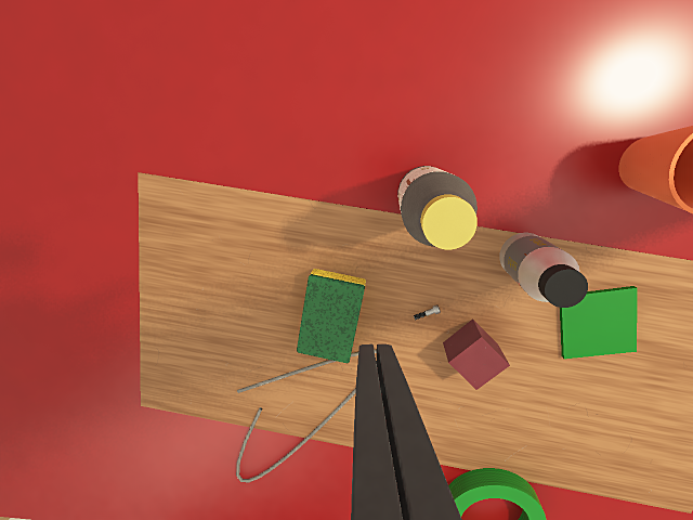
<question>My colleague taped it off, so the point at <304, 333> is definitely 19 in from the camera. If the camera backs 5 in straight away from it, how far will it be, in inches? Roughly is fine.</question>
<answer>24</answer>
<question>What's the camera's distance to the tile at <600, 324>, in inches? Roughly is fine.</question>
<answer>18</answer>
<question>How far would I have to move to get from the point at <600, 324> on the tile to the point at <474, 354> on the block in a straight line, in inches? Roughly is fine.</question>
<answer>6</answer>
